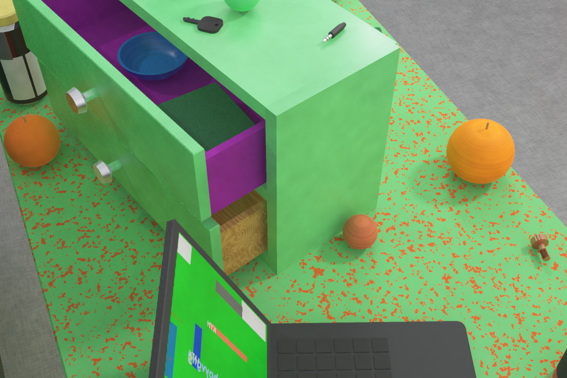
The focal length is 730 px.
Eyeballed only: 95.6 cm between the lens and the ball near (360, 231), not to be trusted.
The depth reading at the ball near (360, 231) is 80.6 cm.
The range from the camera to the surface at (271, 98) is 65.2 cm.
